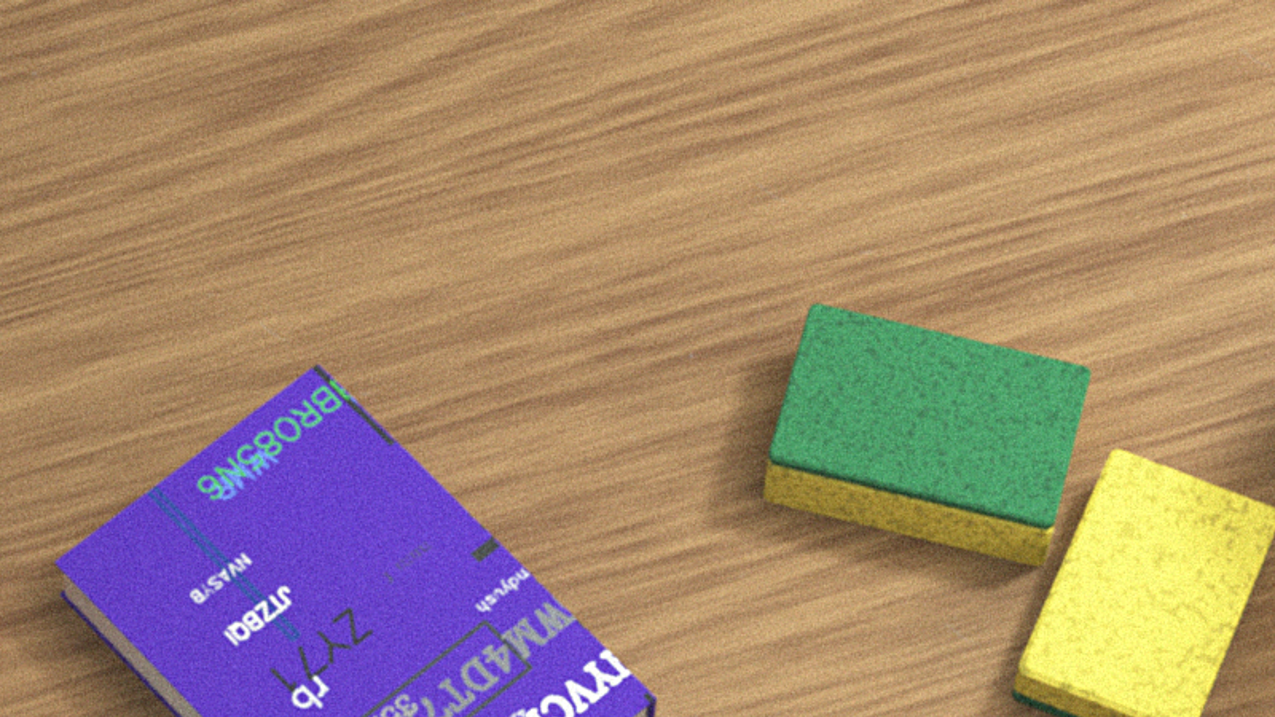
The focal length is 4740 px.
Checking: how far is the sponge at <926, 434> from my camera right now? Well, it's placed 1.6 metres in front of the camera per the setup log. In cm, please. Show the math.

Depth = 160.0 cm, as given
So the depth is 160.0 cm.
